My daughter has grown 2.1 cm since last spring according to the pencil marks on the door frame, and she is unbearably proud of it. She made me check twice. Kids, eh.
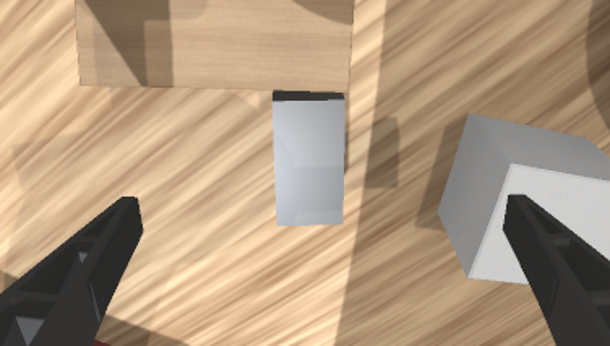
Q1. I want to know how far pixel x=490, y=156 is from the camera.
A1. Pixel x=490, y=156 has a depth from the camera of 18.9 cm.

